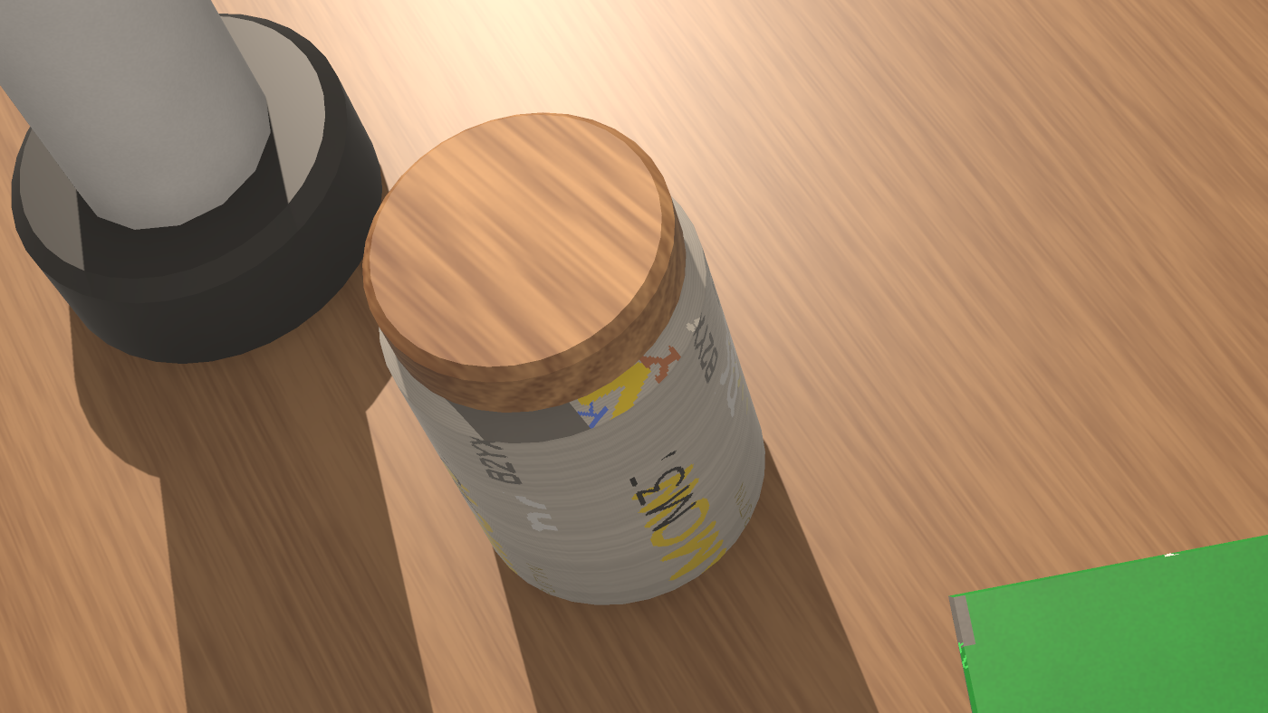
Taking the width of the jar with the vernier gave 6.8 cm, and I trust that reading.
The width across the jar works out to 6.8 cm.
